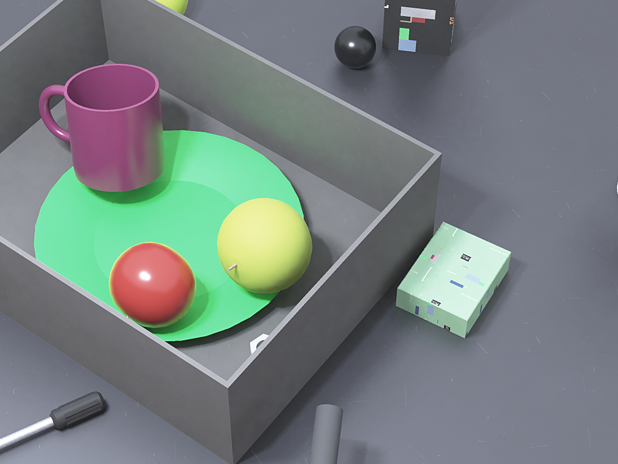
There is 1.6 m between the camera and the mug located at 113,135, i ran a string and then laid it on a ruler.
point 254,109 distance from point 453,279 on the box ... 0.3 m
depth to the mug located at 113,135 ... 1.6 m
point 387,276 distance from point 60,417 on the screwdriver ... 0.4 m
